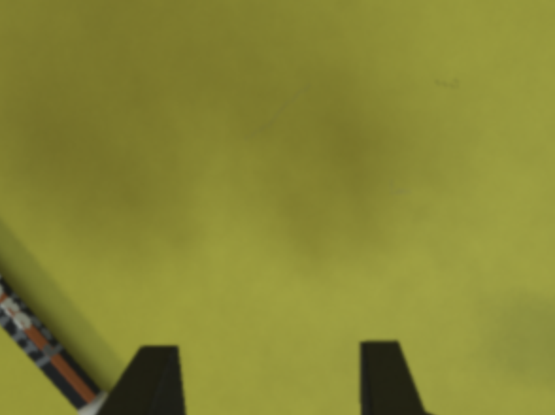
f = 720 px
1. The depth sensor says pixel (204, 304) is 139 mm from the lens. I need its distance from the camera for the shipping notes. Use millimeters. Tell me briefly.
It's 139 mm away.
